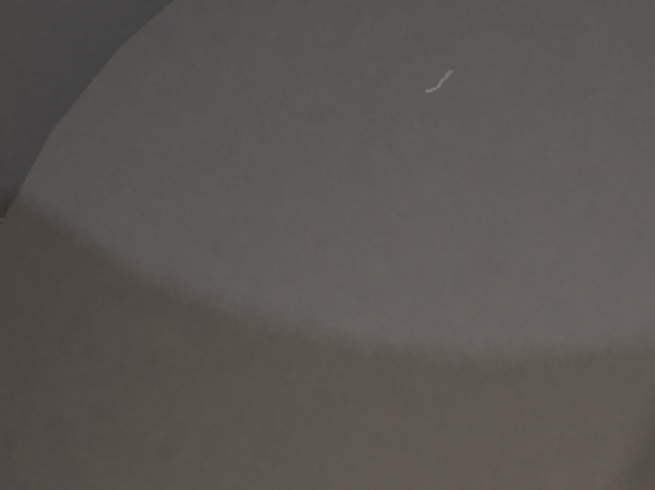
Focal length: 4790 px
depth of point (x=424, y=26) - 69.8 cm
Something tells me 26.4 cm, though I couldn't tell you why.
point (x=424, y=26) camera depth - 69.8 cm
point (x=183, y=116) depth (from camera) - 69.2 cm
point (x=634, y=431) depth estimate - 67.3 cm
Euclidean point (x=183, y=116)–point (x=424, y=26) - 3.8 cm
